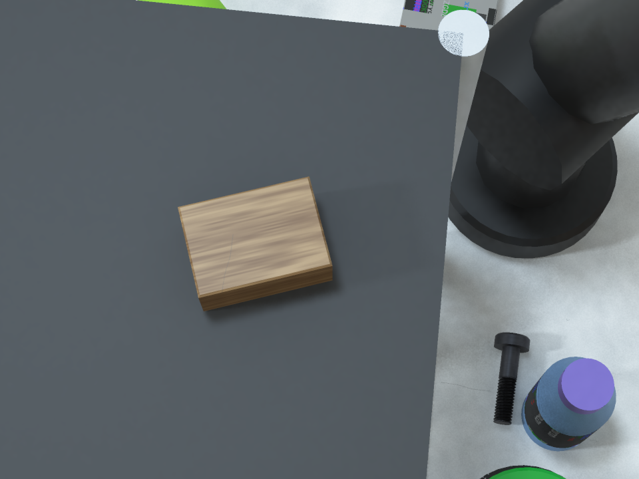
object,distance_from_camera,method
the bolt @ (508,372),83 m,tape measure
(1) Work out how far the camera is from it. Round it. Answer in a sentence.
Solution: 83 m can't be right. It looks like about 83 cm.
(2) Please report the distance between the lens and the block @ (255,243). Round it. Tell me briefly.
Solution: Approximately 50 cm.
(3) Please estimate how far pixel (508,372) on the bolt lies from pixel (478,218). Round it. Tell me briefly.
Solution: Estimated: 10 cm.
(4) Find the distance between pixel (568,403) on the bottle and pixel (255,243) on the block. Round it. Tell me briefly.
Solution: Close to 30 cm.
